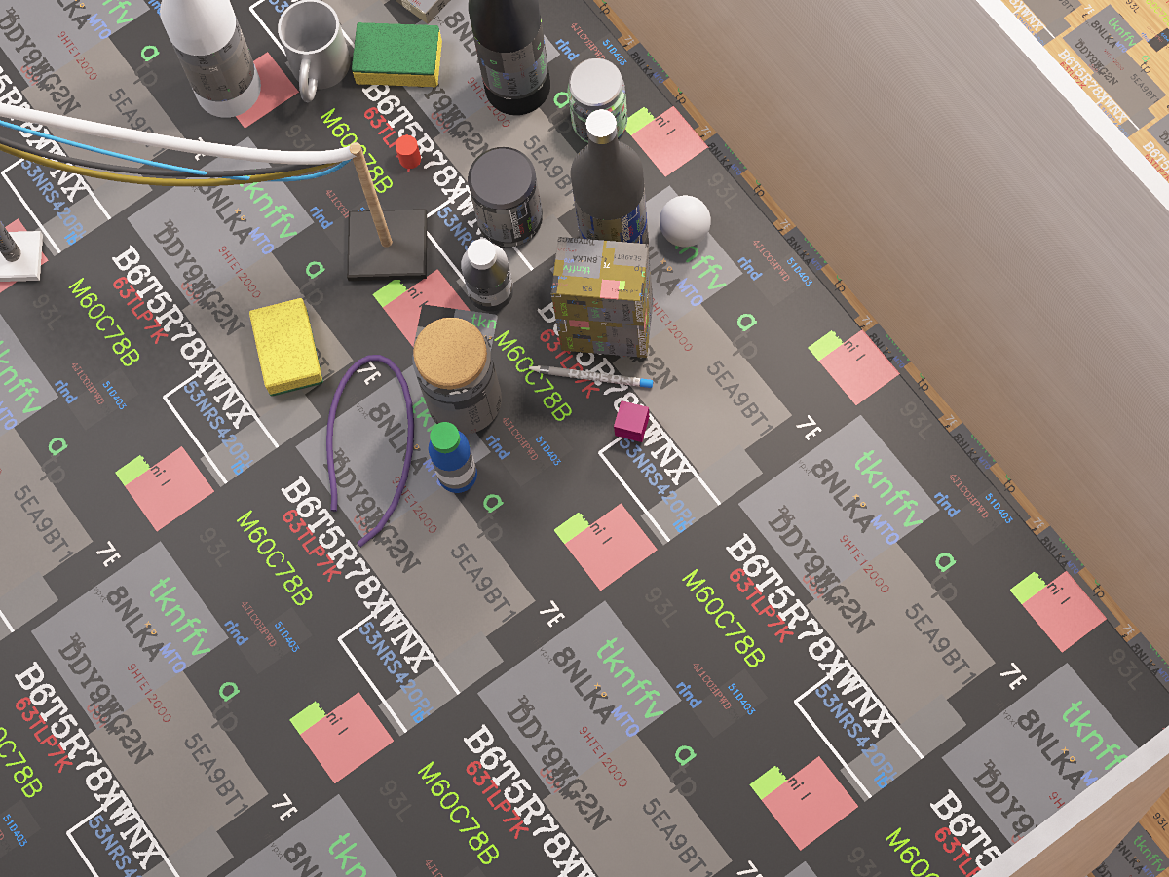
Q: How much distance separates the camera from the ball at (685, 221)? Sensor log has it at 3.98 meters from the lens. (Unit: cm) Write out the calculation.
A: Distance from the camera = 398.0 cm, as given
No estimate is needed, so the answer is 398.0 cm.
